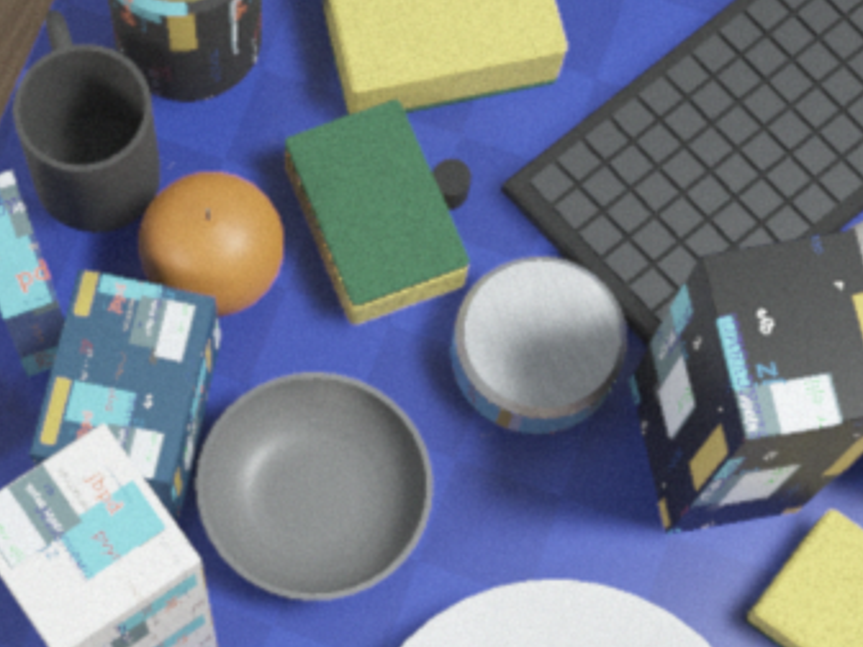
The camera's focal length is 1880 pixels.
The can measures 8.5 cm across.
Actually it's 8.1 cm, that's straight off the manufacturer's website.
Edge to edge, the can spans 8.1 cm.
